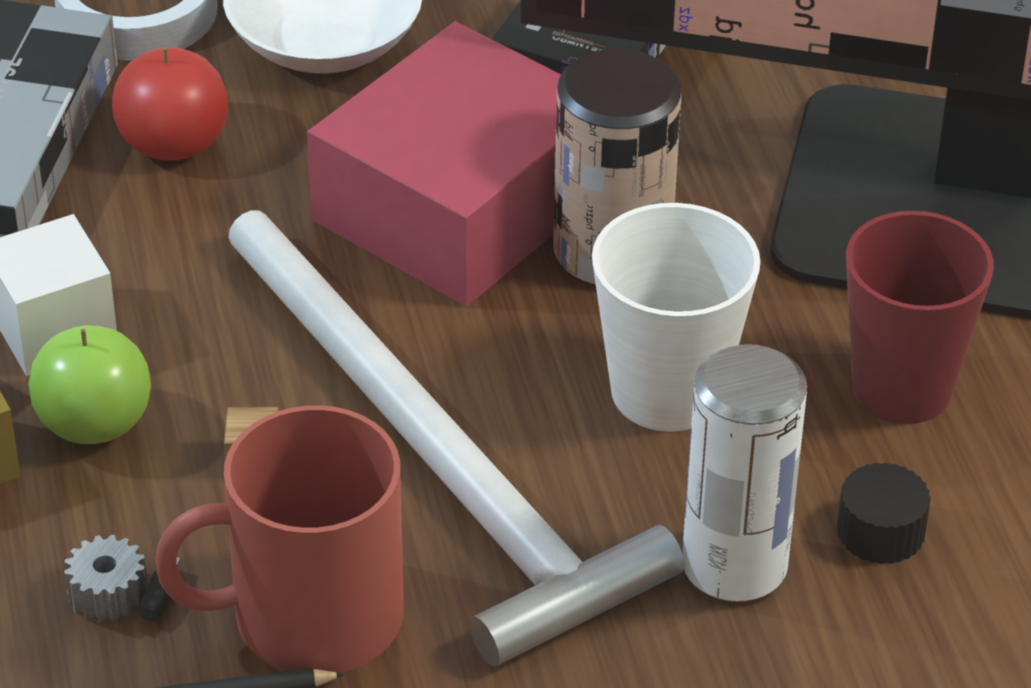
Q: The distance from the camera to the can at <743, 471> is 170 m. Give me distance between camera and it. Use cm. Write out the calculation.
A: 170 m can't be right, so I'll go by the picture.
Actual size ≈ 5.2 cm
Edges: (689, 468), (796, 478)
Size in pixels = √((796 - 689)² + (478 - 468)²) = 107 px
Focal length ≈ 3010 px
Depth = focal length · actual size / size in pixels = 3010 · 5.2 / 107 = 146.3 cm
